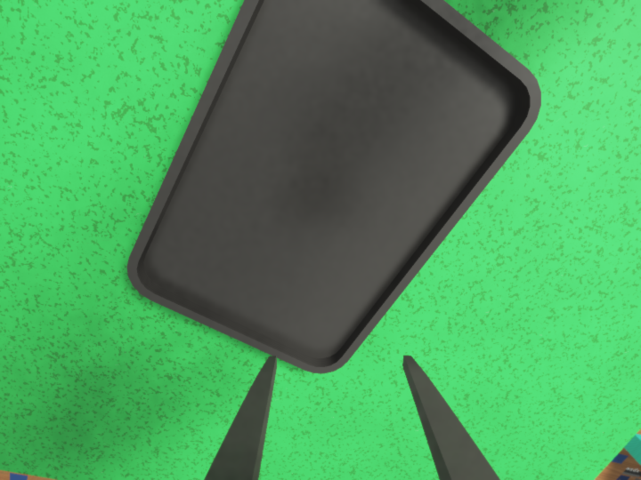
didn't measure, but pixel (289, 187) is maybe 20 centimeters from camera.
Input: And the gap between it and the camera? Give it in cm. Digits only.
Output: 25
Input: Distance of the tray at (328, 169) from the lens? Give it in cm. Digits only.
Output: 24.6
